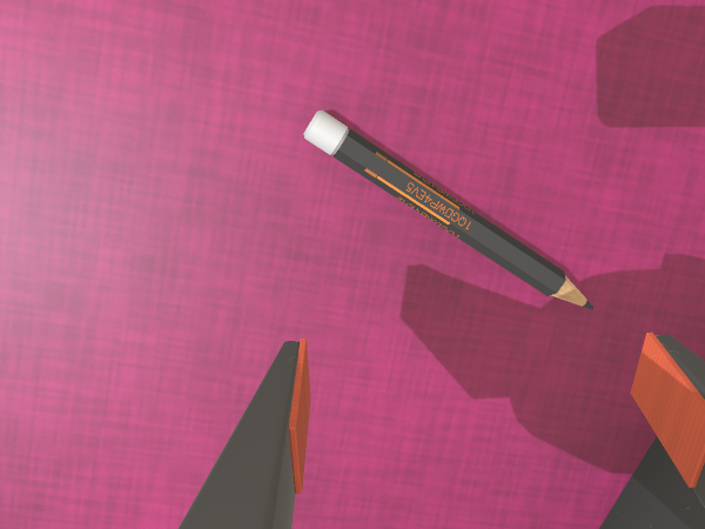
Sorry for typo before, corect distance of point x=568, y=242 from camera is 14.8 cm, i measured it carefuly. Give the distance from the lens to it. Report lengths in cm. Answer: 14.8 cm.
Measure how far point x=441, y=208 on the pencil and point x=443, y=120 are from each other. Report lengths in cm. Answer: About 2.2 cm.
